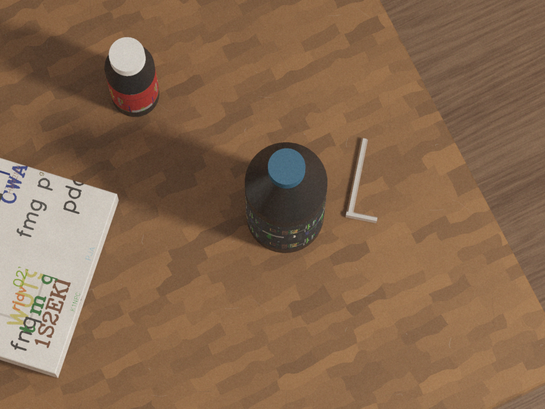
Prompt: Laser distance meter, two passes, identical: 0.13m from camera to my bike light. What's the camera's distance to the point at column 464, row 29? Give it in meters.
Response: 2.87m, roughly.

